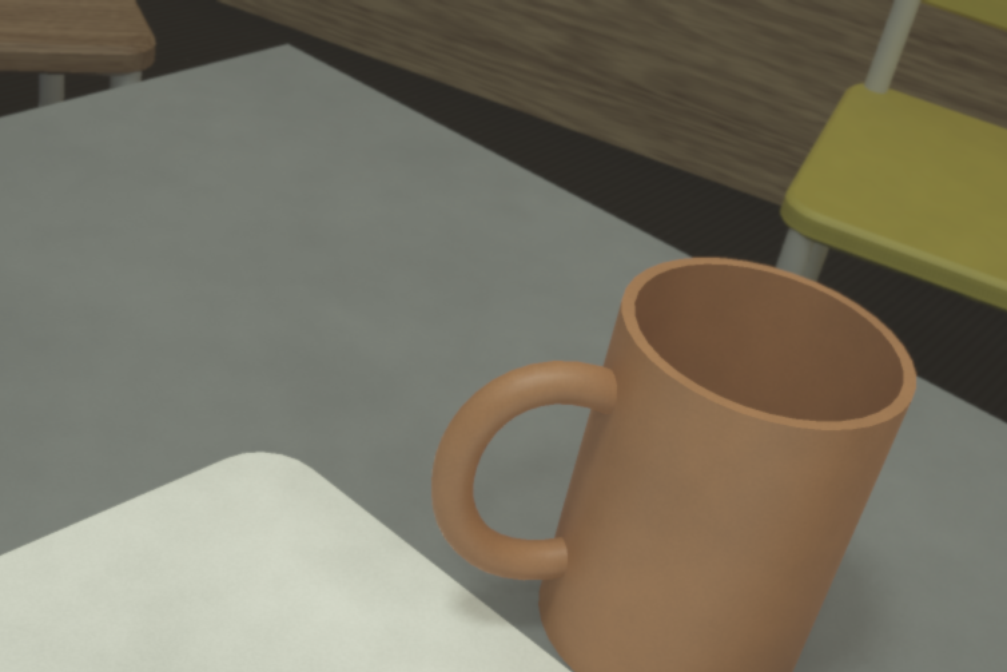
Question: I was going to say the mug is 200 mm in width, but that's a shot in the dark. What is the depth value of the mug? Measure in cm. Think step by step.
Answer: Physical size ≈ 9.3 cm
Edge pixels: (480, 388), (846, 548)
Apparent size = √((846 - 480)² + (548 - 388)²) = 399 px
Focal length ≈ 1460 px
Depth = focal length × physical size / apparent size = 1460 × 9.3 / 399 = 34.0 cm
